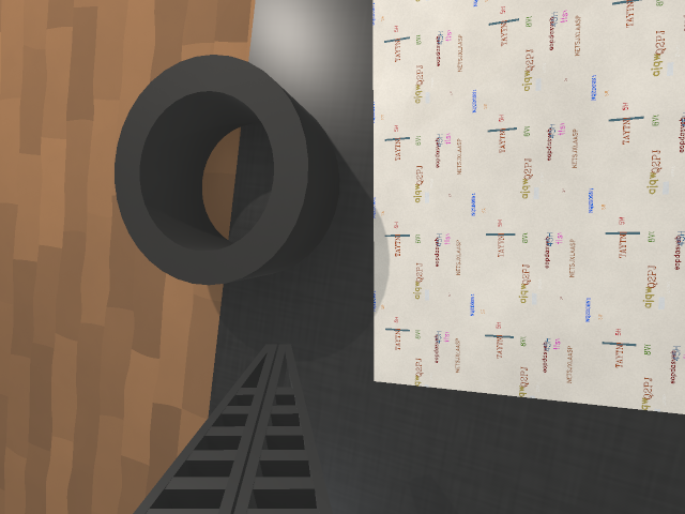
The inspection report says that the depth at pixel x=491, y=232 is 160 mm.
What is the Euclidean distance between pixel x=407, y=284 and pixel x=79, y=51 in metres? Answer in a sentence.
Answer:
Pixel x=407, y=284 and pixel x=79, y=51 are 0.255 m apart.
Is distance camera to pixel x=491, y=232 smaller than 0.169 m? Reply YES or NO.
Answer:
YES
